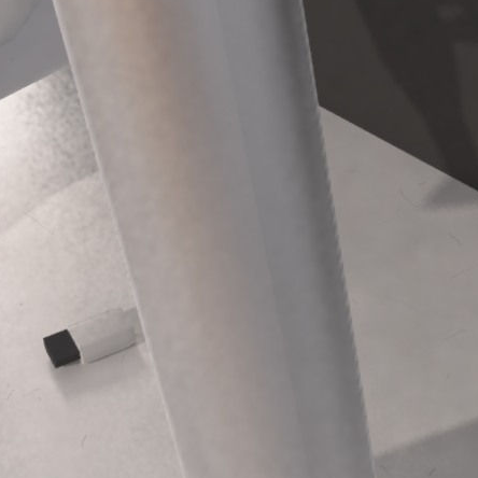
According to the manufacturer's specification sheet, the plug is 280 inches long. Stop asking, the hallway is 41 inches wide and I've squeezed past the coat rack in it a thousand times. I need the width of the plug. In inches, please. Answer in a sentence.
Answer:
I'd estimate 1.1 inches.
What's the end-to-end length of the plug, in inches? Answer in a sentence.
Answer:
That 280 inches doesn't fit this picture. I'd estimate 2.3 inches.
